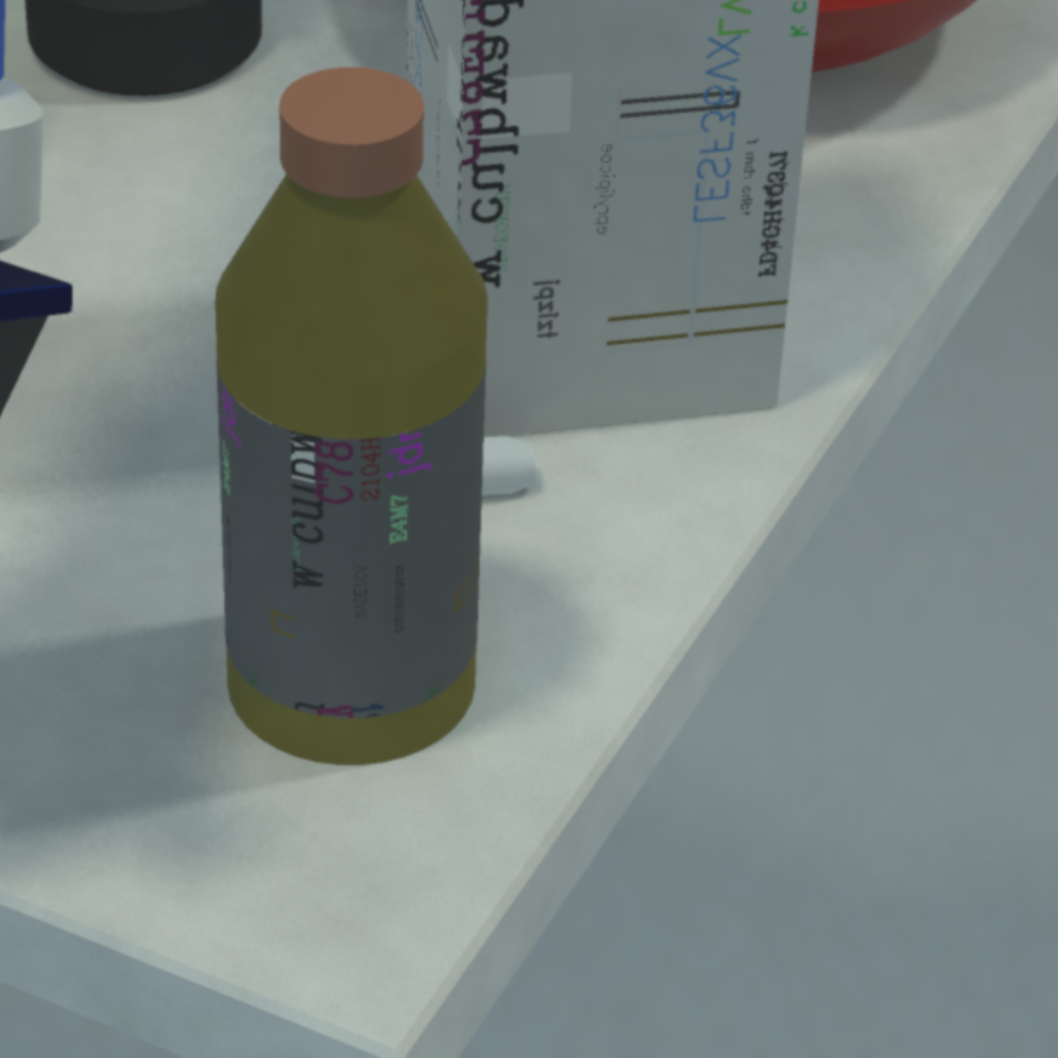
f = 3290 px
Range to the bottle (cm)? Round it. The depth is 70 cm.
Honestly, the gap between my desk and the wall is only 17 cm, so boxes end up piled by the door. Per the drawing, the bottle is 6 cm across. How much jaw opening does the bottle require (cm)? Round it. The answer is 6 cm.
